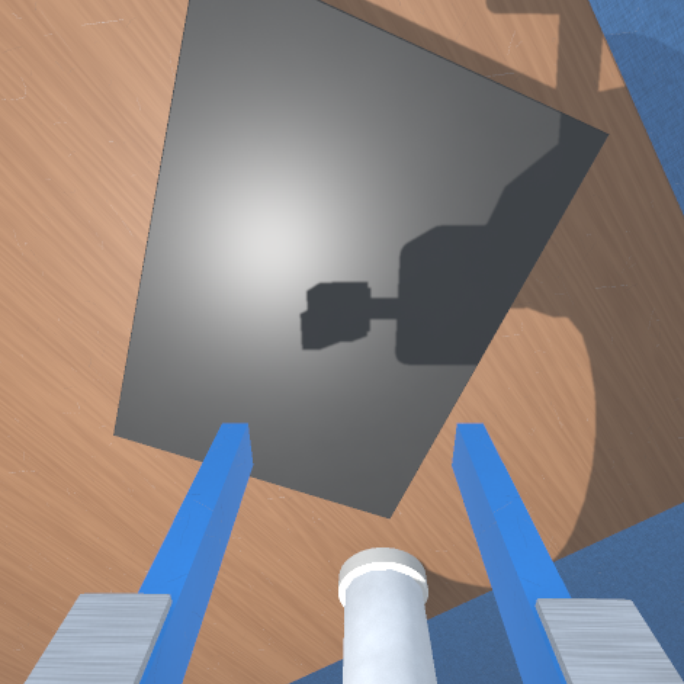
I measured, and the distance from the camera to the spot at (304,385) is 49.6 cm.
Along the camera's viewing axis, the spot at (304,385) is 49.6 cm out.
